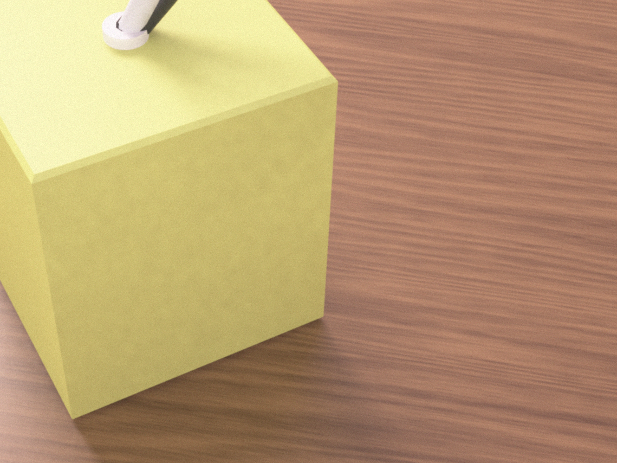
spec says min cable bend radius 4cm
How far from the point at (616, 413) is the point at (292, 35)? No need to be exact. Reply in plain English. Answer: Straight-line distance, the point at (292, 35) to the point at (616, 413): 21cm.
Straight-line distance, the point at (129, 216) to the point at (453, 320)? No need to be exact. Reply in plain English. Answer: Measured point to point, the point at (129, 216) and the point at (453, 320) are 18cm apart.
